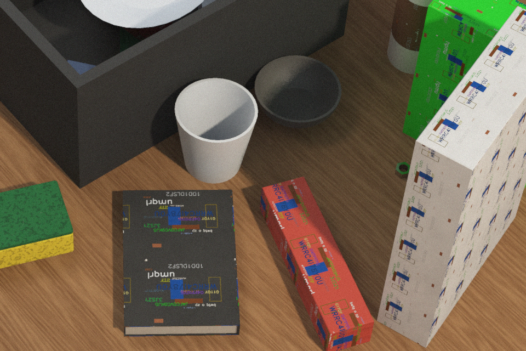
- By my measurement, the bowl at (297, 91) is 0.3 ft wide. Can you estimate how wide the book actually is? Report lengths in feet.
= 0.4
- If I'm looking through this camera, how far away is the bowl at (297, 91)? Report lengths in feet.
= 6.3
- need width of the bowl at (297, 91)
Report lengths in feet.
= 0.3
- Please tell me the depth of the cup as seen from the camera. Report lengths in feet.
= 6.1
